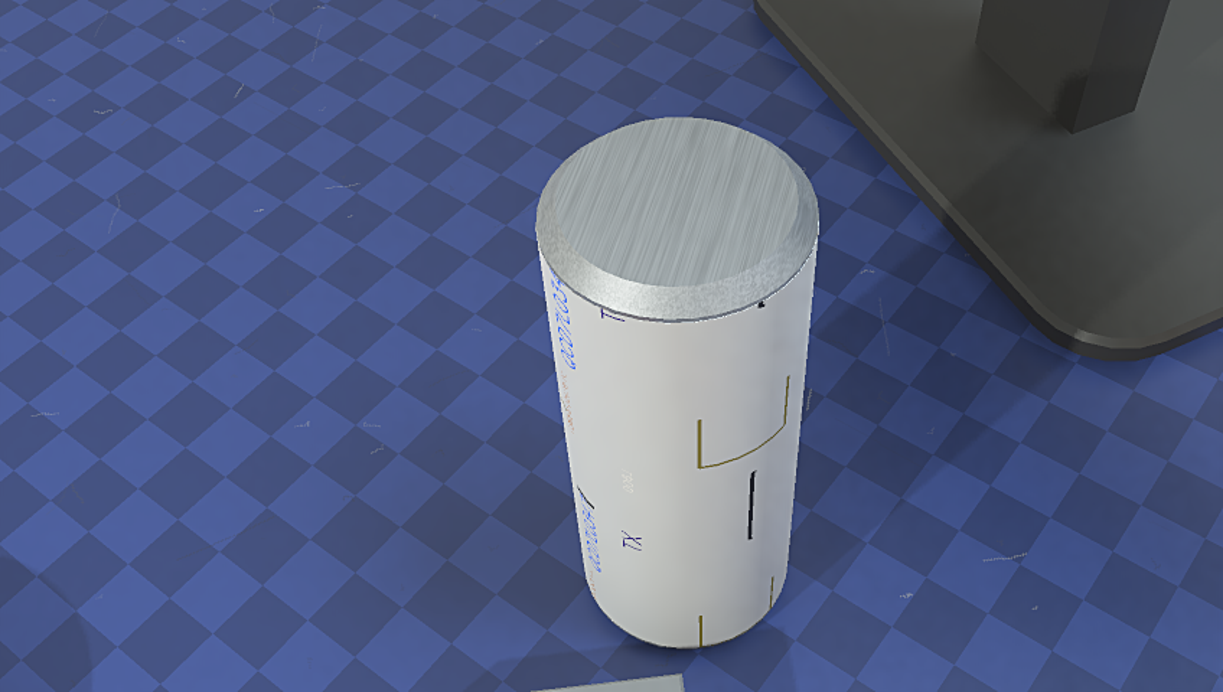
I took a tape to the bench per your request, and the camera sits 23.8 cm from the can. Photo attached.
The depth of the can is 23.8 cm.
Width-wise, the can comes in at 5 cm.
